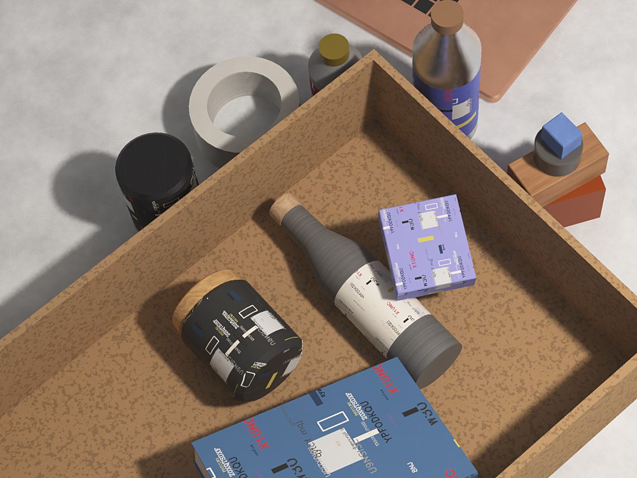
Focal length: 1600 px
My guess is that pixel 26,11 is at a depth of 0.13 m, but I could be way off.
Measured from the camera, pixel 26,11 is 1.75 m away.
